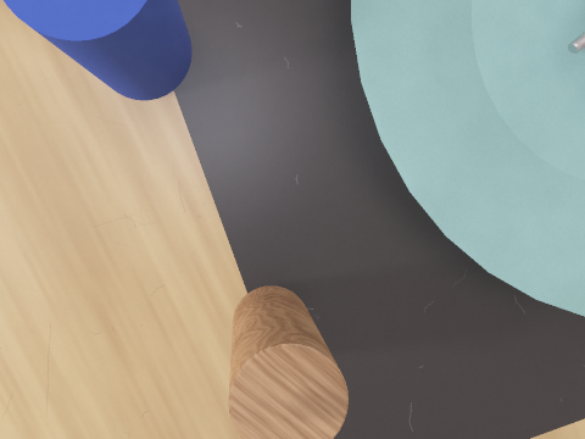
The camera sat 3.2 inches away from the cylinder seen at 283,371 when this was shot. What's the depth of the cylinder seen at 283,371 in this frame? 3.2 inches
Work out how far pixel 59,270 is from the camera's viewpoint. about 4.7 inches
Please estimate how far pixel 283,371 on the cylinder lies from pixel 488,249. about 2.8 inches
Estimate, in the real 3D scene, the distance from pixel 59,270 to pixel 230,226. about 2.2 inches
